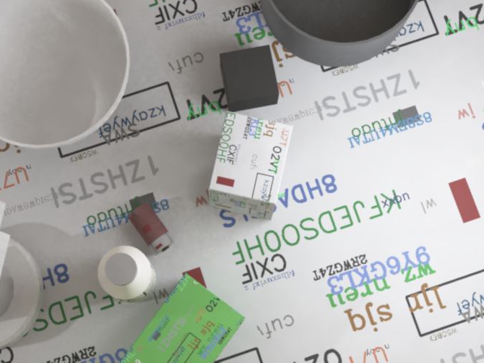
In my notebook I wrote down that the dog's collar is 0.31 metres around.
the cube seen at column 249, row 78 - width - 0.05 metres
